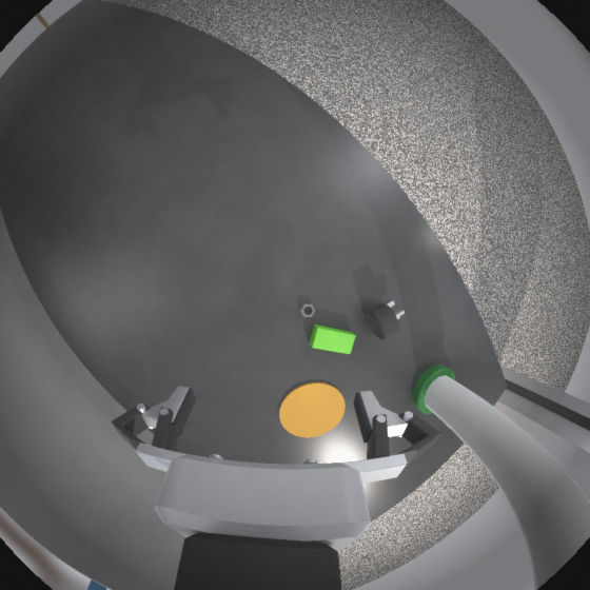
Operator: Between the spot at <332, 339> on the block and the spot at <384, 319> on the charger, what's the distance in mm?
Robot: 70
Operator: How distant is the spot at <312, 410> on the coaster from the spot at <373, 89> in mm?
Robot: 1508
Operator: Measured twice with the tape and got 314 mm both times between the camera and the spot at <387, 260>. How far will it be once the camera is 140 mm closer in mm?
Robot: 174
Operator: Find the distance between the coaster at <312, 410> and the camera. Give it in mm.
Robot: 316
